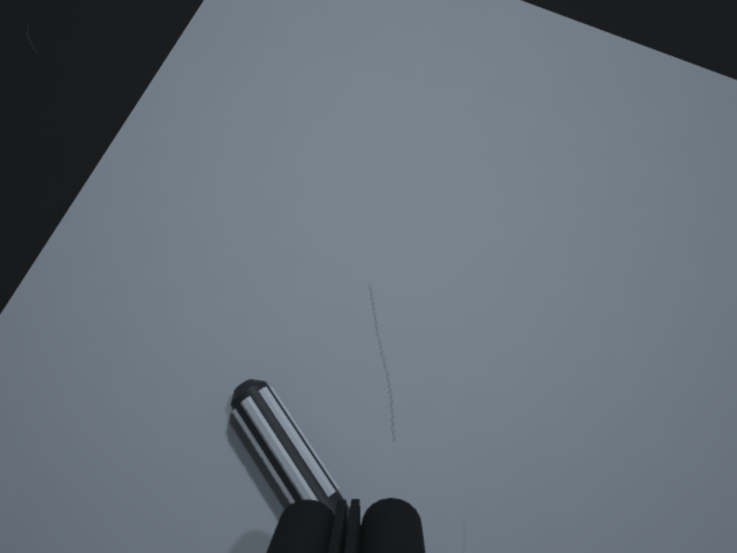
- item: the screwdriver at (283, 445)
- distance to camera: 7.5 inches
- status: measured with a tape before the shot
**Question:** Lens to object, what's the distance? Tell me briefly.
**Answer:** No need to estimate: it's 7.5 inches.

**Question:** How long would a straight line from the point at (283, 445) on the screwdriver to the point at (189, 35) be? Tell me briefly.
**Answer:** It comes to 7.3 inches.

